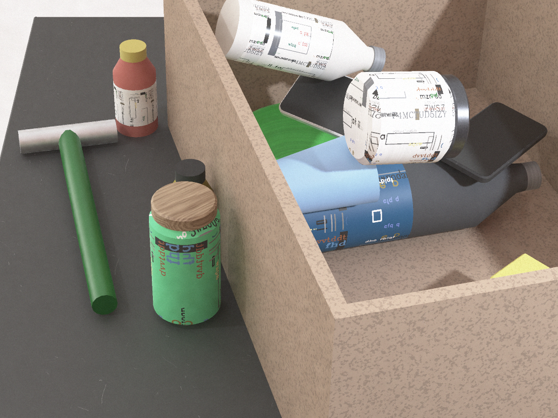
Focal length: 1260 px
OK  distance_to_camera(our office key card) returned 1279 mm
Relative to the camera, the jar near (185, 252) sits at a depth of 1145 mm.
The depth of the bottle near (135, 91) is 1423 mm.
